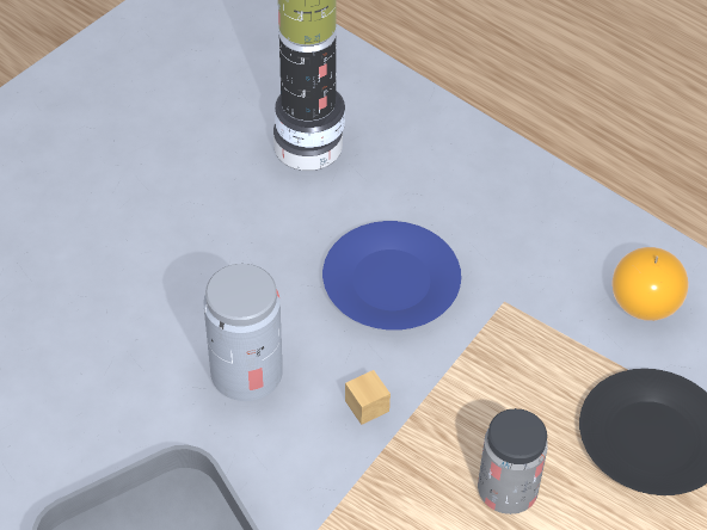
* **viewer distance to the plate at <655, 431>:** 1.65 m
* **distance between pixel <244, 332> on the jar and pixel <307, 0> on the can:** 0.38 m
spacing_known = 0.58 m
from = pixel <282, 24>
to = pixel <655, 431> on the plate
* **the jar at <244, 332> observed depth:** 1.5 m
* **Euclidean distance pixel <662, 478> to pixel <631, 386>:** 0.11 m
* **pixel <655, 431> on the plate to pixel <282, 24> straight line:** 0.58 m
